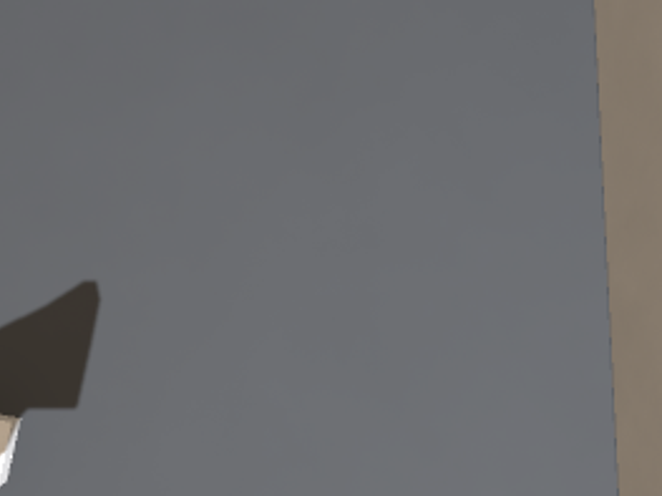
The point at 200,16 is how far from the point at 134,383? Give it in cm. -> Roughly 17cm
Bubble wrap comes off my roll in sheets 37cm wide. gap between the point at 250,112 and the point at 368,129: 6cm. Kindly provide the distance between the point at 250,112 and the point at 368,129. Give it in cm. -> 6cm
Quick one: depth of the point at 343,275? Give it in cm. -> Roughly 41cm
